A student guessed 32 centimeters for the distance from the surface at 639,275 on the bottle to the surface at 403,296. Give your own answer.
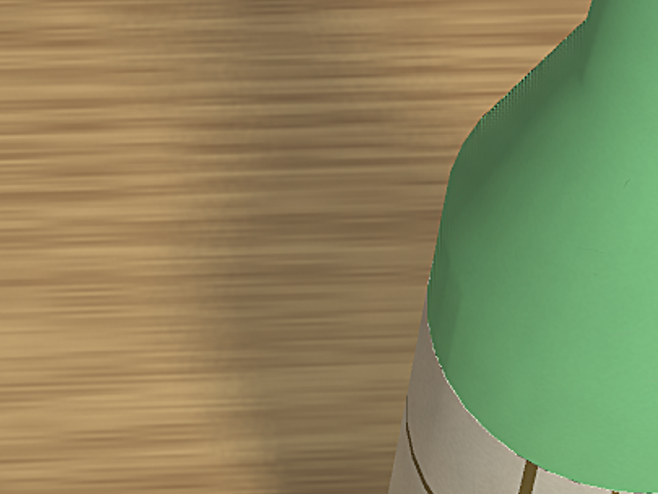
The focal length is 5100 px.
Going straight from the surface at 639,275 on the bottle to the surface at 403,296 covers 18.7 centimeters.
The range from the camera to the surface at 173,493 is 85.3 centimeters.
